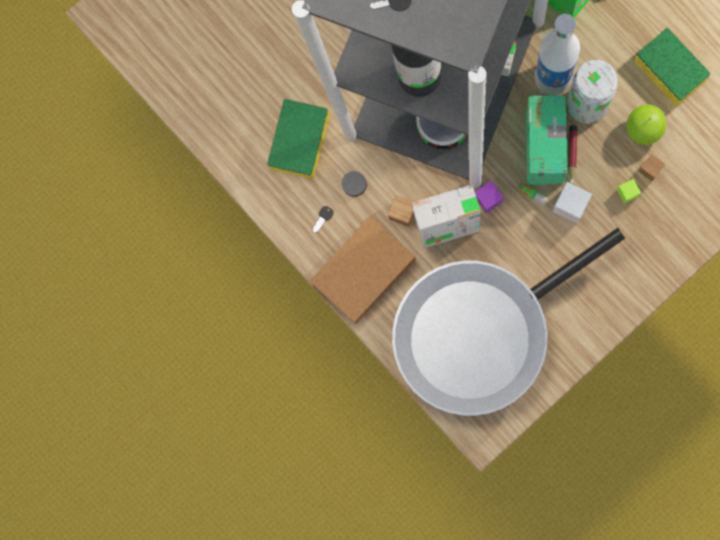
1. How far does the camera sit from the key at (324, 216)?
approx. 1.73 m
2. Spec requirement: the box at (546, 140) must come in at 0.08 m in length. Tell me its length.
approx. 0.14 m
